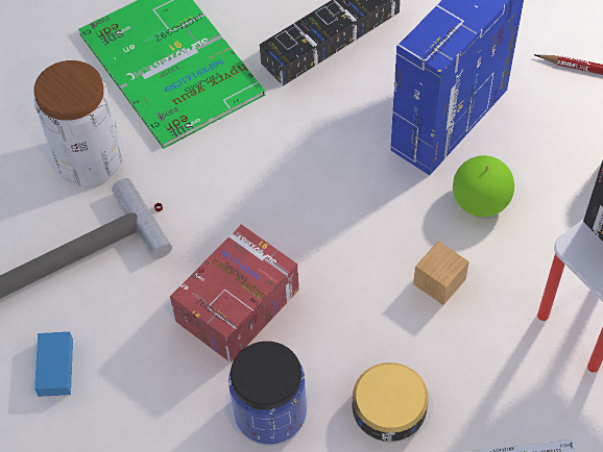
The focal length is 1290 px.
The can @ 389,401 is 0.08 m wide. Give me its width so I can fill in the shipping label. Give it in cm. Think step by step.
Actual span = 8.0 cm (given)
There's nothing to calculate: the width is 8.0 cm.
